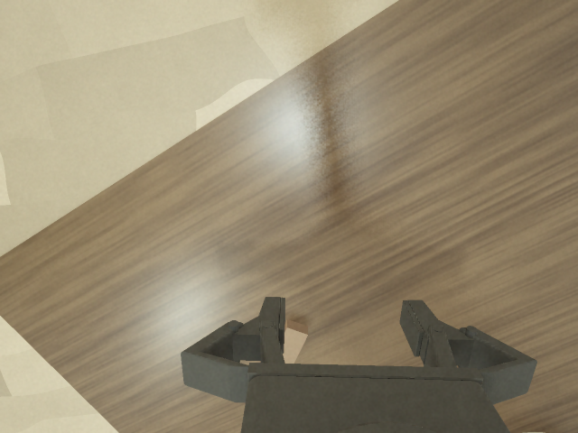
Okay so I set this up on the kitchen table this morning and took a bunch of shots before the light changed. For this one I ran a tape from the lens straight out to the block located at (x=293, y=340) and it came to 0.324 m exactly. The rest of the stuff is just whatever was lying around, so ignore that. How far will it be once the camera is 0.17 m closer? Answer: 0.154 m.
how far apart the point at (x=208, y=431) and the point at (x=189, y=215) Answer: 0.249 m.
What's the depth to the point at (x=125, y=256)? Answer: 0.313 m.
